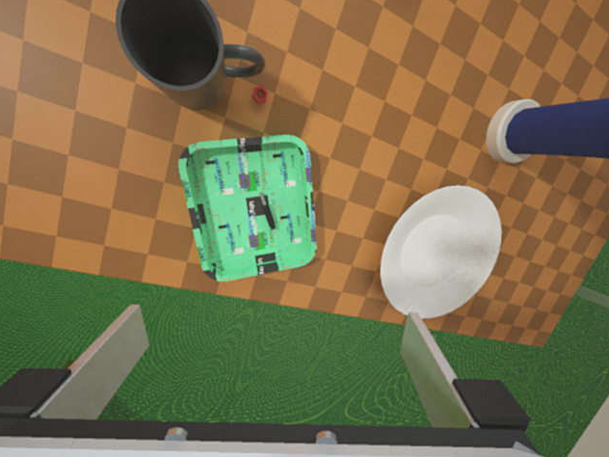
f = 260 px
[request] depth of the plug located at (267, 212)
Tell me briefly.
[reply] About 33 cm.
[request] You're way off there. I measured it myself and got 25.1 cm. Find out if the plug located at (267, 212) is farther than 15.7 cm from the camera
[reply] Yes.
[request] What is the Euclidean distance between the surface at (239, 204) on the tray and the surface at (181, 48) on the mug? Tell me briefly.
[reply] I get 13.1 cm.
